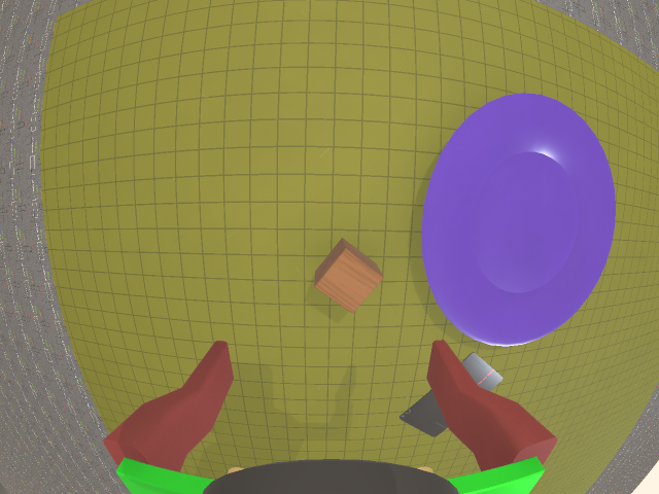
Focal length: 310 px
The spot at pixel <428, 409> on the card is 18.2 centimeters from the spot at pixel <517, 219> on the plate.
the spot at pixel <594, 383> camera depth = 26 centimeters
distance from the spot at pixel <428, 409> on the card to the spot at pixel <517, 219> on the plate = 18.2 centimeters
